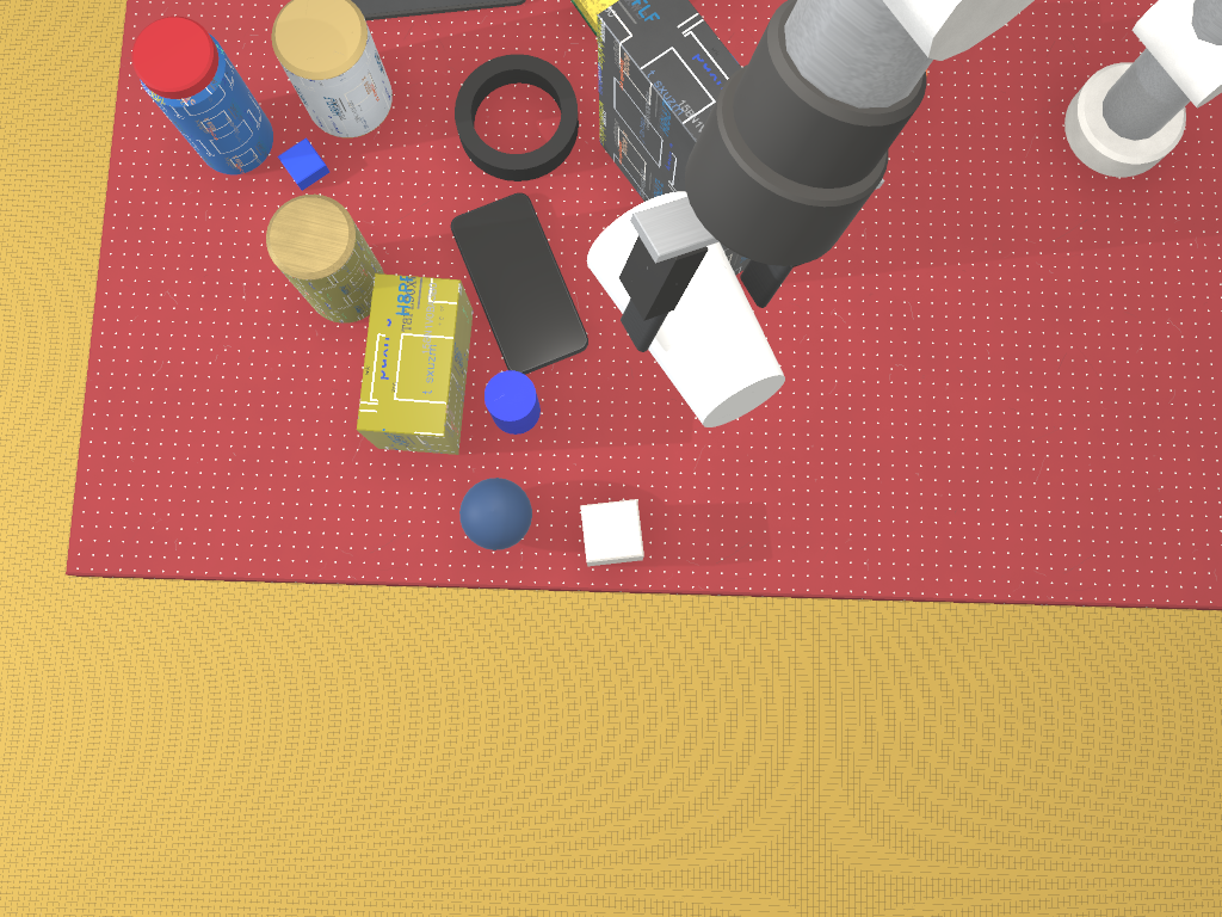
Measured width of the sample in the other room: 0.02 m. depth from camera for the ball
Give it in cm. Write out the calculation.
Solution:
True size ~ 5.5 cm
Edge pixels: (470, 539), (521, 488)
Apparent size = sqrt((521 - 470)**2 + (539 - 488)**2) = 72 px
Focal length ~ 1150 px
Depth = focal length * true size / apparent size = 1150 * 5.5 / 72 = 87.8 cm
